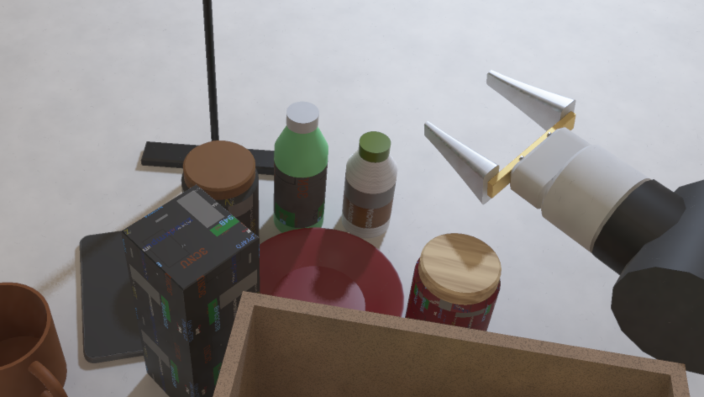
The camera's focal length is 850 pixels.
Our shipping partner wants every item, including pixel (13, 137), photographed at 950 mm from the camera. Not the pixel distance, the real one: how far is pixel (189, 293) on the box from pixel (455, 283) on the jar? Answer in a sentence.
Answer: The straight-line distance between pixel (189, 293) on the box and pixel (455, 283) on the jar is 219 mm.
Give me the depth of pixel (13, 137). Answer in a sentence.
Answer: The depth of pixel (13, 137) is 927 mm.
